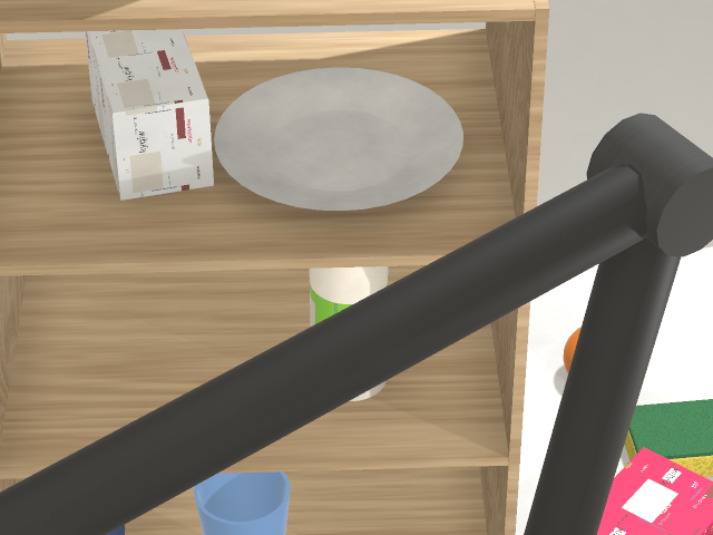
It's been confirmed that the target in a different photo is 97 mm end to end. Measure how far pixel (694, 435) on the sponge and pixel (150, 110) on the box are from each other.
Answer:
626 mm.
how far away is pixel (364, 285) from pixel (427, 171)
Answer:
104 mm.
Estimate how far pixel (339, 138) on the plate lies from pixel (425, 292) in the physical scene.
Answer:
437 mm.
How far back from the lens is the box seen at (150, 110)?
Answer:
1357 mm.
